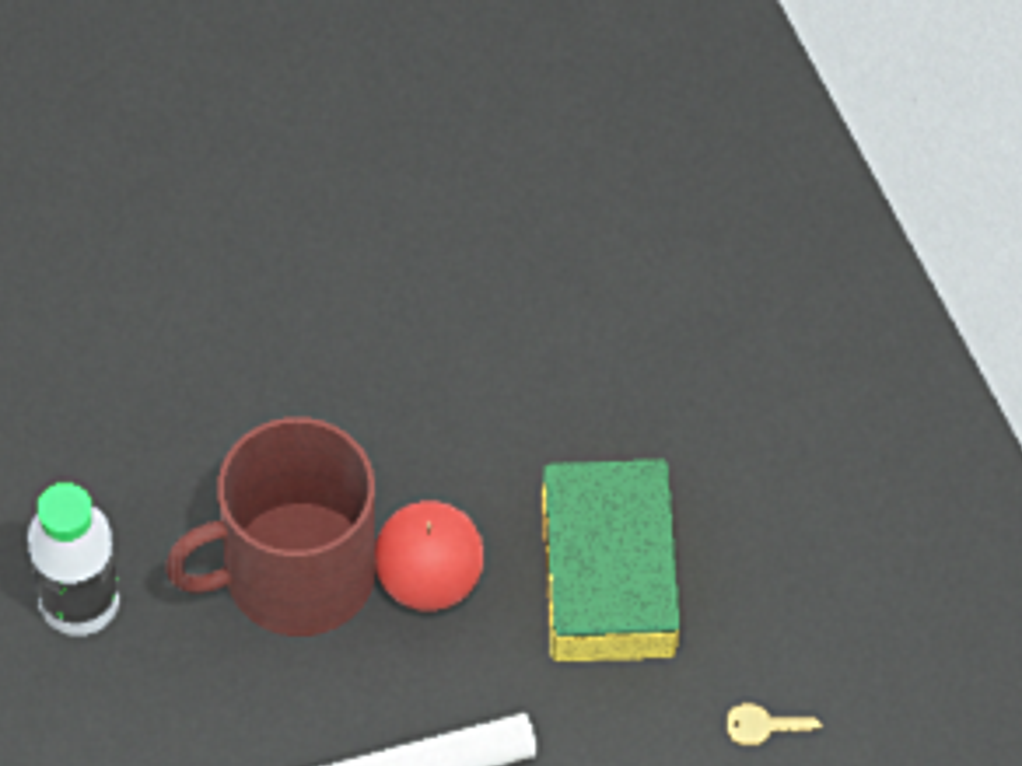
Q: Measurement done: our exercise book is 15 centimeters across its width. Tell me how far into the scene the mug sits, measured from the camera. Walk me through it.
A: Real size: about 9.9 cm
Endpoints: (218, 488), (371, 565)
Size in the image = sqrt((371 - 218)^2 + (565 - 488)^2) = 171 px
Focal length: about 4280 px
Distance from the camera = focal length * real size / size in the image = 4280 * 9.9 / 171 = 247.8 cm
